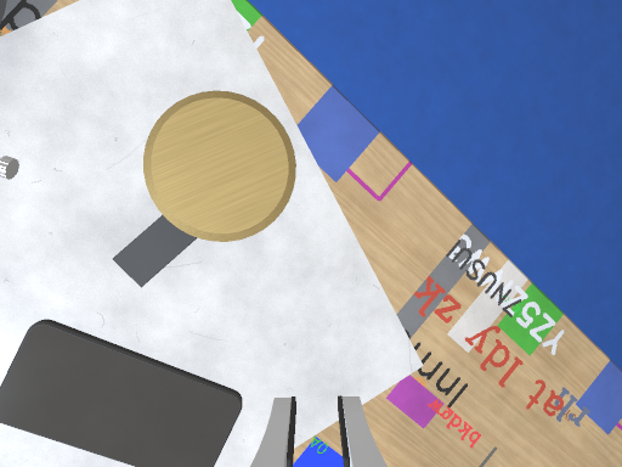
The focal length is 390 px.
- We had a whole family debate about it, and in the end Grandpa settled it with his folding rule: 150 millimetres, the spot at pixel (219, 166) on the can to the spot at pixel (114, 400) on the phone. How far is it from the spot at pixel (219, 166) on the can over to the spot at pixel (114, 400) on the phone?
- 150 millimetres
